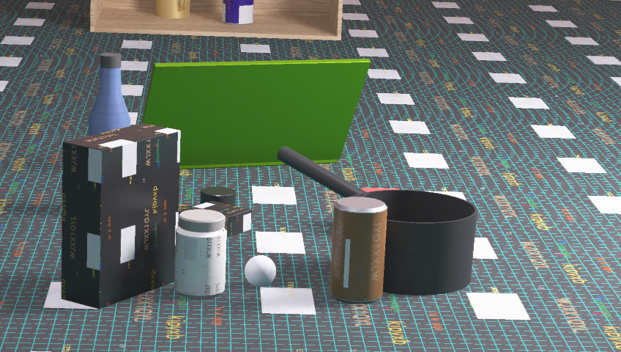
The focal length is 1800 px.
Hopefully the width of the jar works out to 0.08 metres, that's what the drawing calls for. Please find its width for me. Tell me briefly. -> About 0.06 metres across.
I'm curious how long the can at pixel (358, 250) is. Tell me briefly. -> close to 0.13 metres
